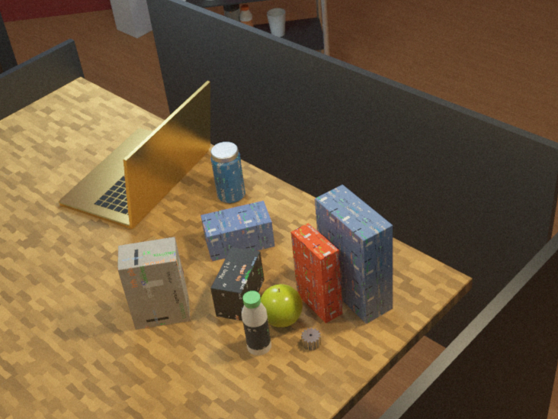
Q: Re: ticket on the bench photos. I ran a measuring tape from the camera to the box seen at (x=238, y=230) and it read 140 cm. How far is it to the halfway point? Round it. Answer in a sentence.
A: That comes to 70 cm.
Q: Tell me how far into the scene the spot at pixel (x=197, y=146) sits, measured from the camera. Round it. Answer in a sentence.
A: Seen from the camera, the spot at pixel (x=197, y=146) lies at a depth of 162 cm.
